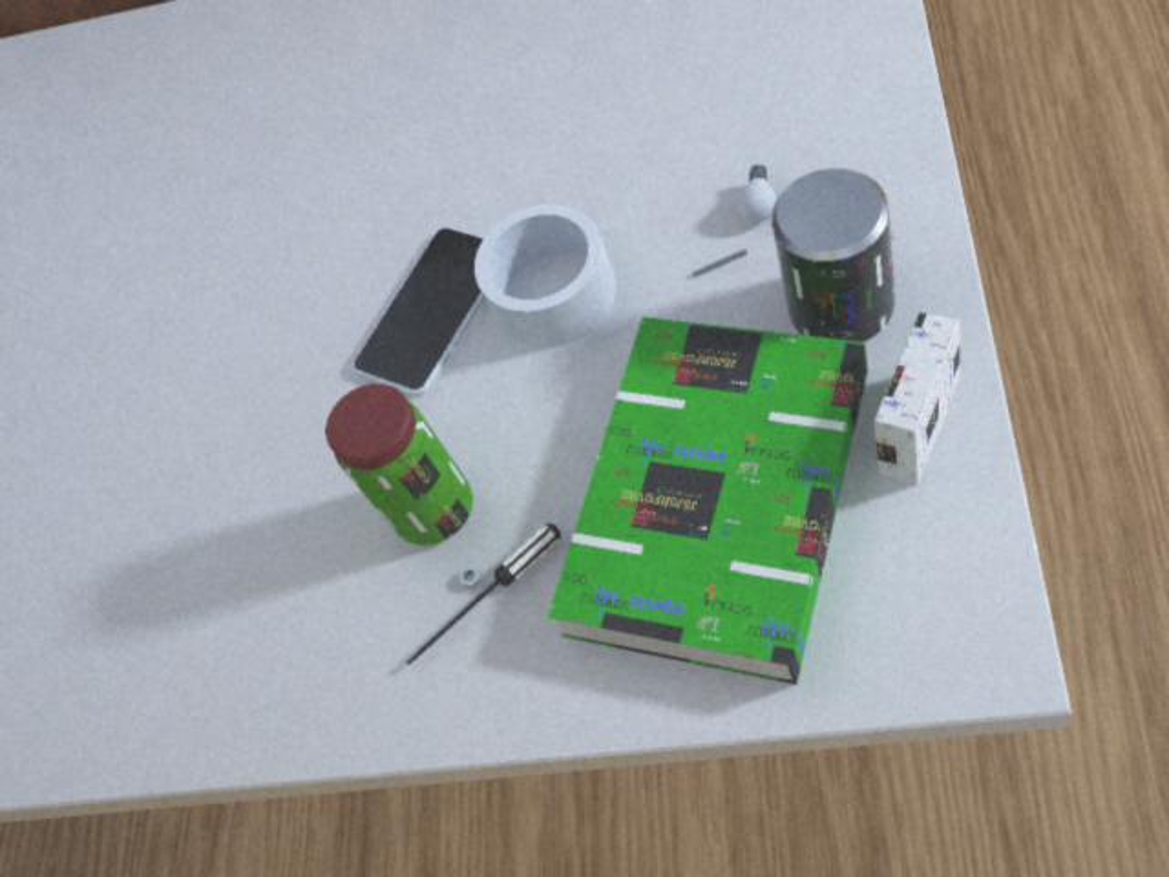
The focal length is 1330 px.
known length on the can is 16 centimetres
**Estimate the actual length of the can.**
16 centimetres

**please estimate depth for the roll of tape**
140.1 centimetres

